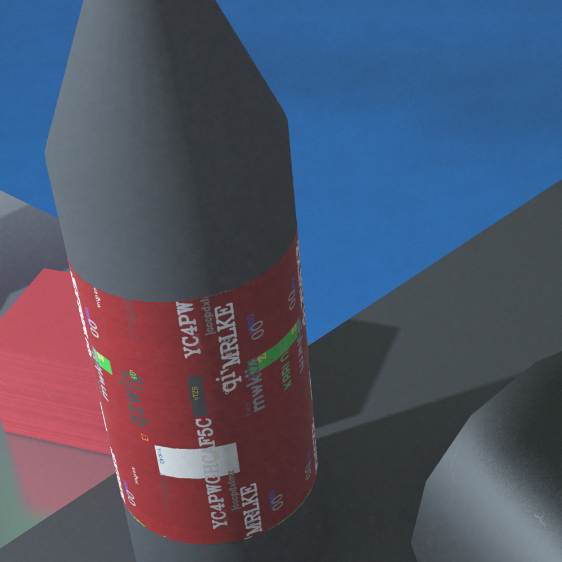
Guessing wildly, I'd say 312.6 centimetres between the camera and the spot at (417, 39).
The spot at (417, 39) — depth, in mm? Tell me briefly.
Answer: Around 2264 millimetres.
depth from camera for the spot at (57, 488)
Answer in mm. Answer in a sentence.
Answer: The depth is 522 millimetres.
